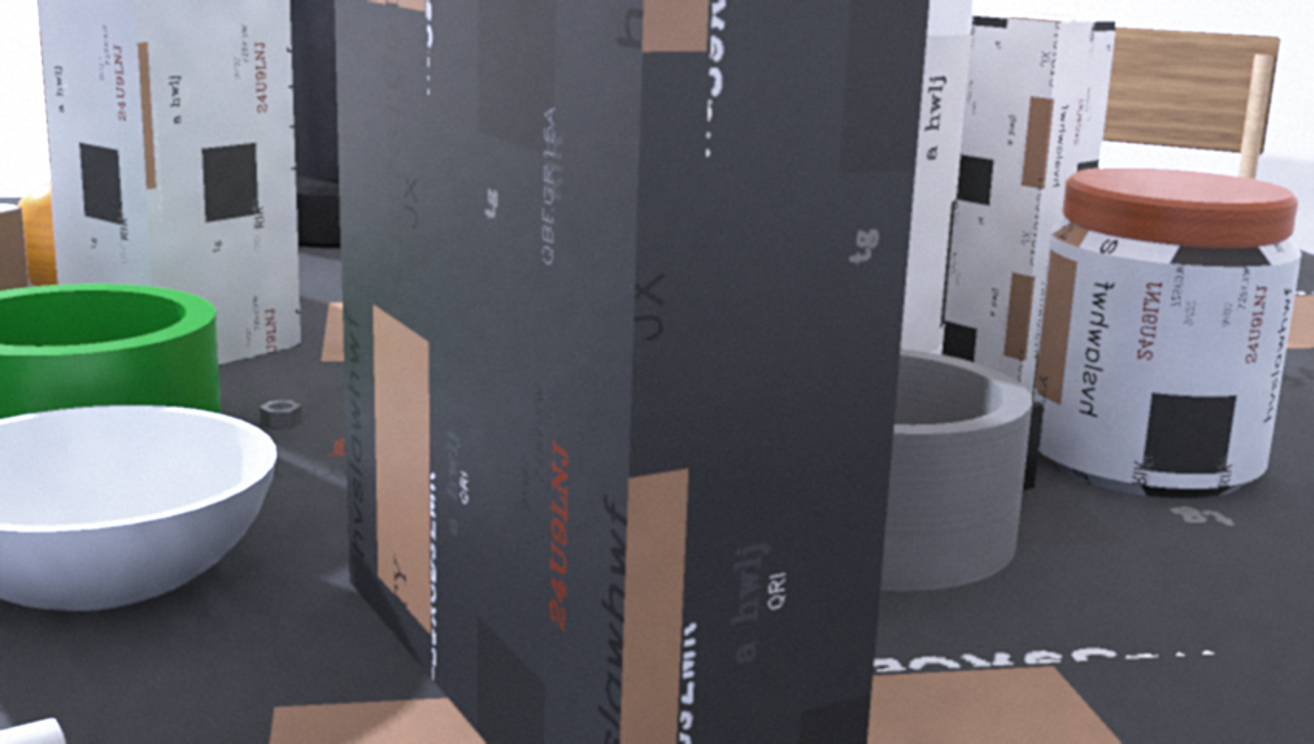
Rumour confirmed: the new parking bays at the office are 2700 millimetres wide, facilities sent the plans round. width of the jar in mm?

about 81 millimetres

